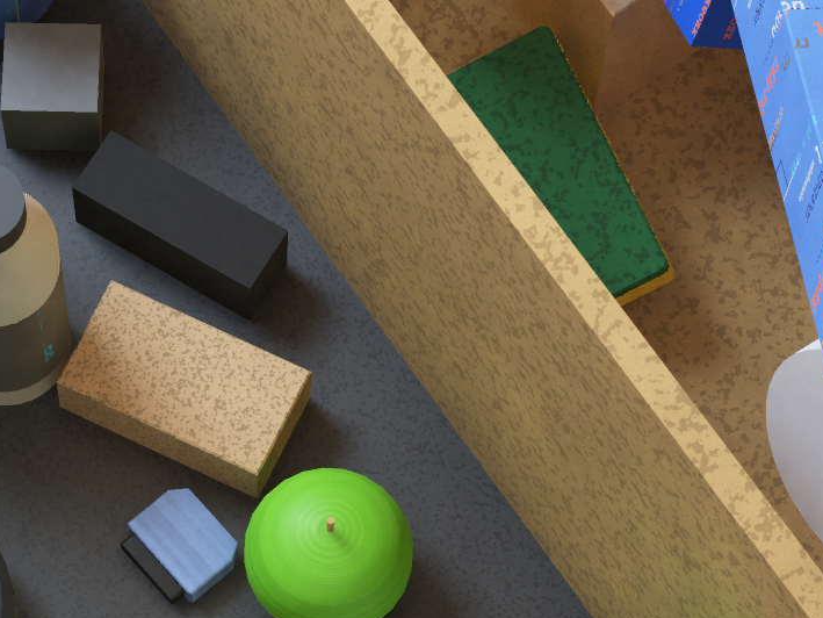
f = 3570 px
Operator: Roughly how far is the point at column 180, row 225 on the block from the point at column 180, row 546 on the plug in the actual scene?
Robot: about 0.12m
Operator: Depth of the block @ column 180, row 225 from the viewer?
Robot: about 1.31m
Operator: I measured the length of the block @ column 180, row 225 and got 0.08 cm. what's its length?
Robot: I think there's been a mix-up: it looks like 0.08m, not 0.08 cm.
